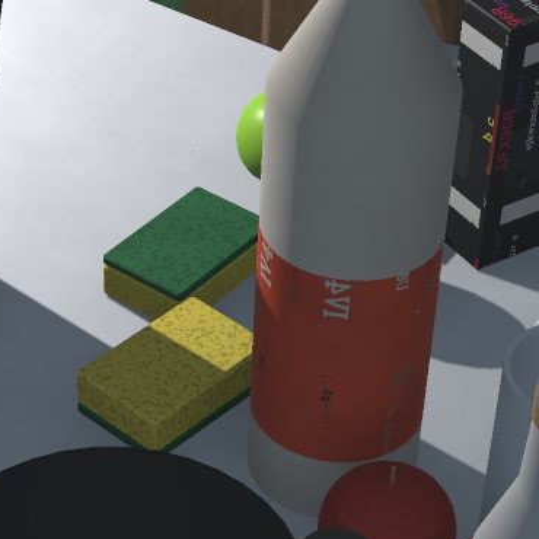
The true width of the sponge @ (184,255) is 6.2 cm.
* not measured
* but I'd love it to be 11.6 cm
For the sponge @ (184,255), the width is 6.2 cm.
